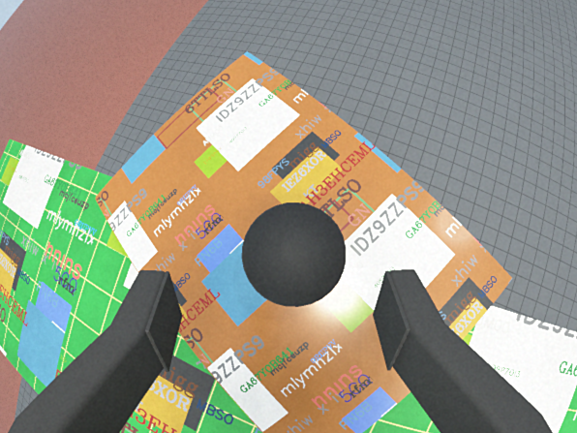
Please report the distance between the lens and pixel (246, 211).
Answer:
16.4 cm
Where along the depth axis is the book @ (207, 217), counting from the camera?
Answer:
16.7 cm
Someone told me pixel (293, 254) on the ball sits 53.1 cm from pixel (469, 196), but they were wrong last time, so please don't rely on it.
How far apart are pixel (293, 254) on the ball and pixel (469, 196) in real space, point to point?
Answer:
12.5 cm
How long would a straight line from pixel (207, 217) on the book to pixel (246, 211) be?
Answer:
2.2 cm
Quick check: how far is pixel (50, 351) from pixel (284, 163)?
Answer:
23.9 cm
